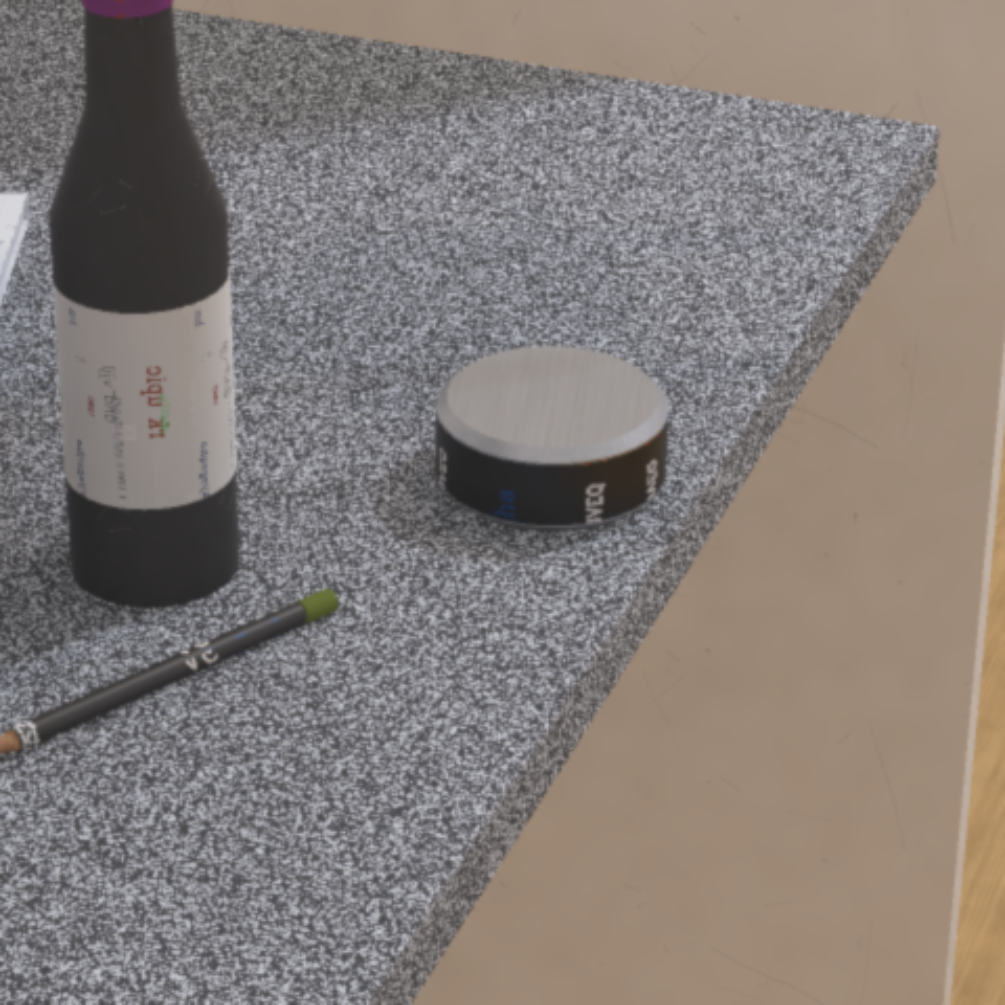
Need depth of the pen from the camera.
45.9 inches
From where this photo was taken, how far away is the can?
49 inches
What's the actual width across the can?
3.3 inches
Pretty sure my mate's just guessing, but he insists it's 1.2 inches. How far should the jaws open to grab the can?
3.3 inches
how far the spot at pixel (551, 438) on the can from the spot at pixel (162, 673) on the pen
6.9 inches
